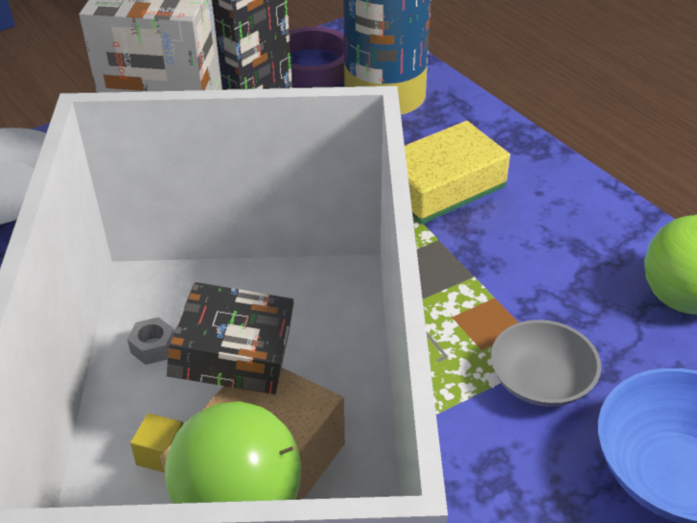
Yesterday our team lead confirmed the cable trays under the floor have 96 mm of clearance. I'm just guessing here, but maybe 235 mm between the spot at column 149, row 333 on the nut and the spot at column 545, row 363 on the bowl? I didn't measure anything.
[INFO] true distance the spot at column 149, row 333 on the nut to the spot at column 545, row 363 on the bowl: 318 mm.
